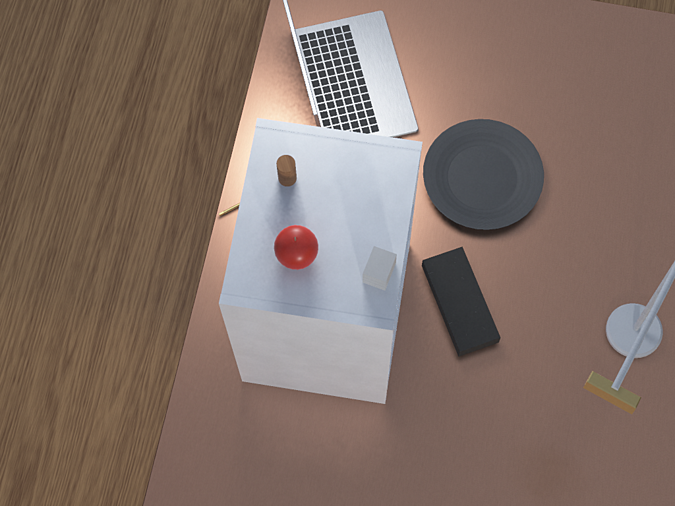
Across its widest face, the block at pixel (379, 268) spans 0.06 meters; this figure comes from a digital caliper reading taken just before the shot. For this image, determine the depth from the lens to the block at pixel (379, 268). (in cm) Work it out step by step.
Physical size = 6.0 cm, as given
Opposite edges: (367, 263), (392, 273)
Size in pixels = sqrt((392 - 367)^2 + (273 - 263)^2) = 27 px
Focal length: about 1290 px
Distance from the camera = focal length * physical size / size in pixels = 1290 * 6.0 / 27 = 286.7 cm
